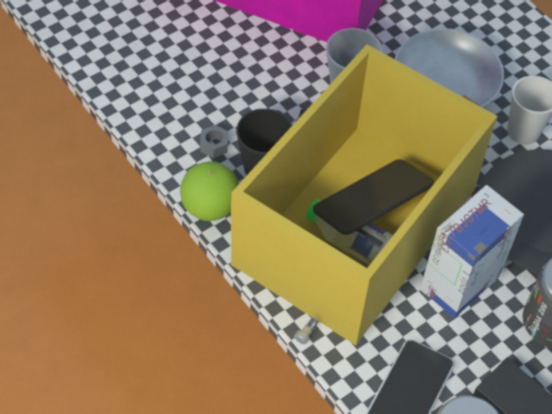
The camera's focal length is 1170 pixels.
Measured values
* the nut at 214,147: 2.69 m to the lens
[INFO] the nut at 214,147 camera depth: 2.69 m.
